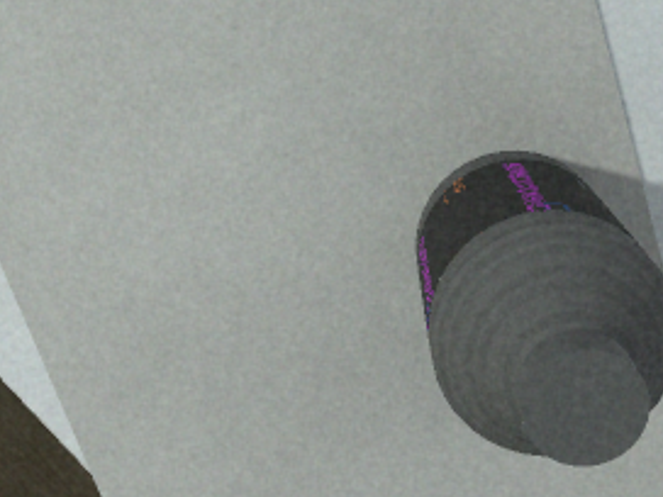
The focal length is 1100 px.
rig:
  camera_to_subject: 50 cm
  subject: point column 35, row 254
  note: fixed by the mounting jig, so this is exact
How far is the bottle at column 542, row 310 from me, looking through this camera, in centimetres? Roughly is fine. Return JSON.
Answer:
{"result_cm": 34}
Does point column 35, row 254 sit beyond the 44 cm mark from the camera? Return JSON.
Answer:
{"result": true}
